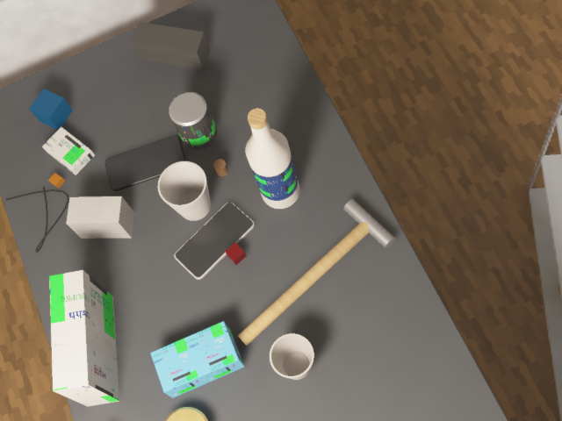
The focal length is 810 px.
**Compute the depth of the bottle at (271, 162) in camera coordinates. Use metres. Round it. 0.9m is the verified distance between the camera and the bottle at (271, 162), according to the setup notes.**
0.9m, going by the figure you gave.

